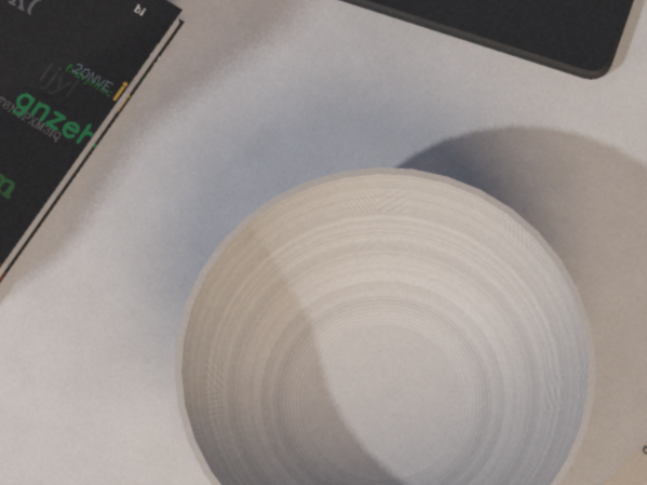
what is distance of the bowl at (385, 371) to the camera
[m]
Approx. 1.114 m.
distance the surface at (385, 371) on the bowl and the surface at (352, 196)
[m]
Approx. 0.081 m.
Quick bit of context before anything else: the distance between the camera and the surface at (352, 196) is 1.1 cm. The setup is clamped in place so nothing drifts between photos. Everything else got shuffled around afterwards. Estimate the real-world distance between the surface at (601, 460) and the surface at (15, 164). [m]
Approx. 0.29 m.
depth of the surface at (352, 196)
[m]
1.1 cm can't be right. It looks like about 1.092 m.
